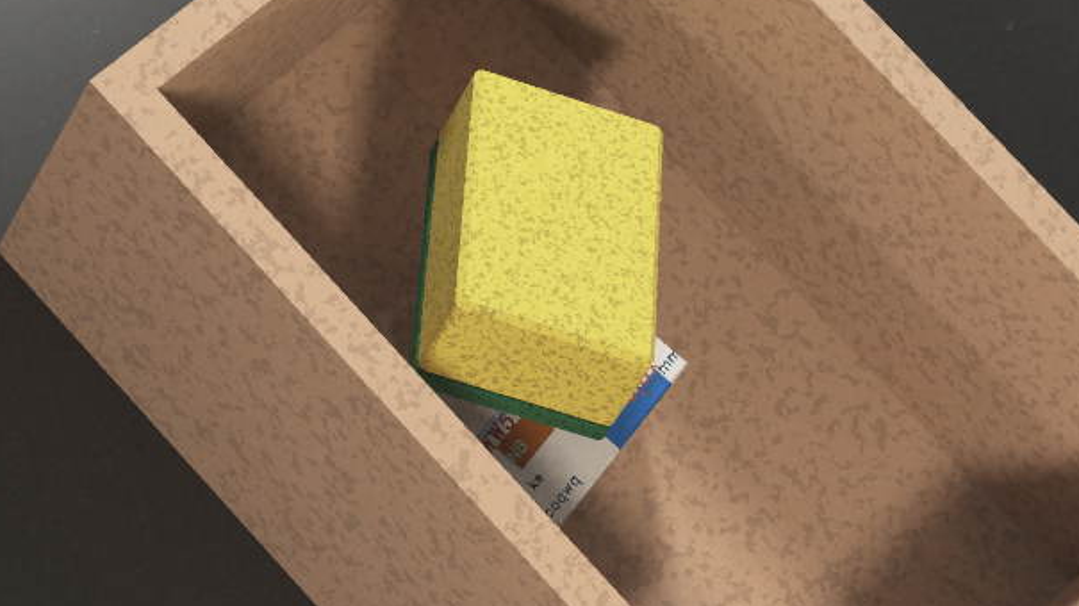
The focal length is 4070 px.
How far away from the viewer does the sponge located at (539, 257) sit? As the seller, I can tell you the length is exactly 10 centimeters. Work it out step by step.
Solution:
Physical span = 10.0 cm, as given
Edge pixels: (526, 418), (557, 95)
Span in the image = √((557 - 526)² + (418 - 95)²) = 324 px
Distance from the camera = focal length × physical span / span in the image = 4070 × 10.0 / 324 = 125.6 cm
